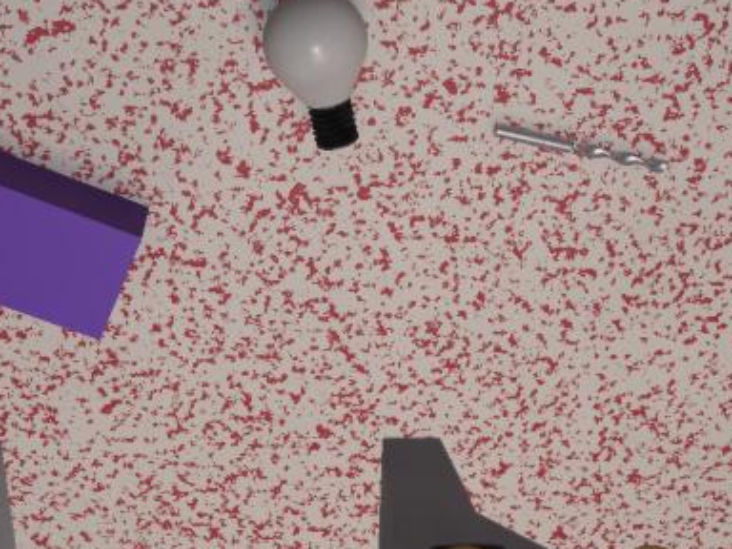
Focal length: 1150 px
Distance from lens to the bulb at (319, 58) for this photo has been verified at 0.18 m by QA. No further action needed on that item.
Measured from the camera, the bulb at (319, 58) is 0.18 m away.
